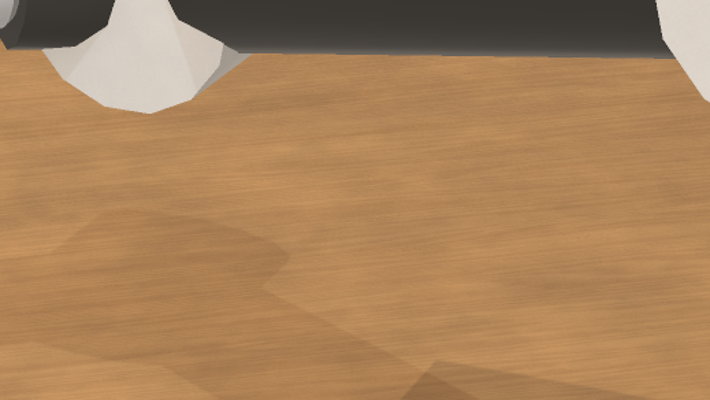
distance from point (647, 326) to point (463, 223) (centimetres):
13.8
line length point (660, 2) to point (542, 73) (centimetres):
72.4
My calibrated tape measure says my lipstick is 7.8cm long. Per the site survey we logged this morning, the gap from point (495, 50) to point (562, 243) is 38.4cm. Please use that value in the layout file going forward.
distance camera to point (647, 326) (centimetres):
117.9
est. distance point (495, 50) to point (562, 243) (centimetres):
38.4
